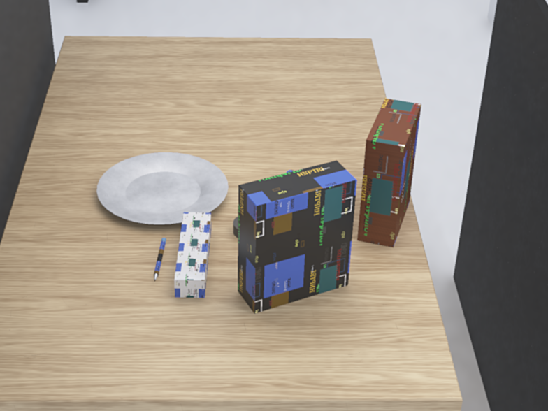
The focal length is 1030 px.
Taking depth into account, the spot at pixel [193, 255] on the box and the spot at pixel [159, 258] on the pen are 0.07 m apart.
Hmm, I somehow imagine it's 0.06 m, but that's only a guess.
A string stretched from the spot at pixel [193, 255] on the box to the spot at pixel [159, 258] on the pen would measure 0.07 m.
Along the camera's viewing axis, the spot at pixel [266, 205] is 1.48 m out.
